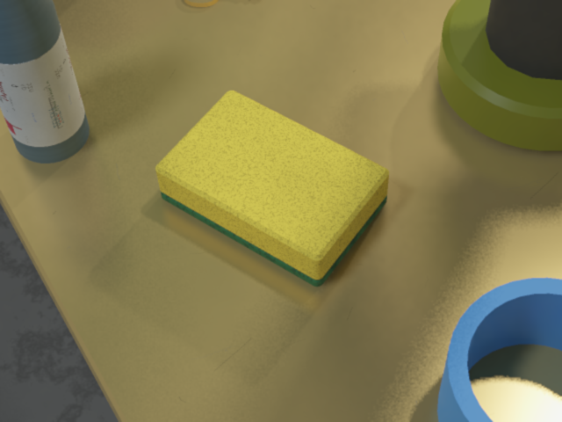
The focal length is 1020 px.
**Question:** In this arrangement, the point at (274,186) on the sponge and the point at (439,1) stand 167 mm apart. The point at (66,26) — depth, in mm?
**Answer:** 544

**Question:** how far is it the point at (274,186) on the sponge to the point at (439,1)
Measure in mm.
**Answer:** 167

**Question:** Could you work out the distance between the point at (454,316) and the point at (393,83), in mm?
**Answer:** 136

